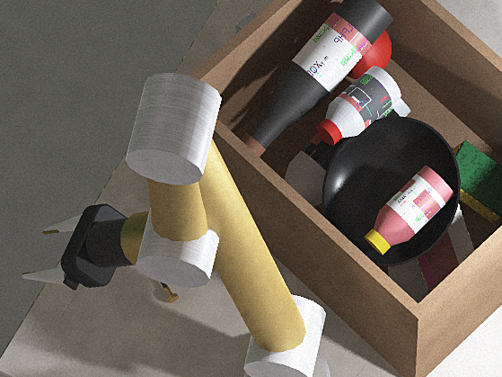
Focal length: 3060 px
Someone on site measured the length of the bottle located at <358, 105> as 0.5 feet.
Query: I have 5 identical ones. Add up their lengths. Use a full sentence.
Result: That comes to 2.5 feet.
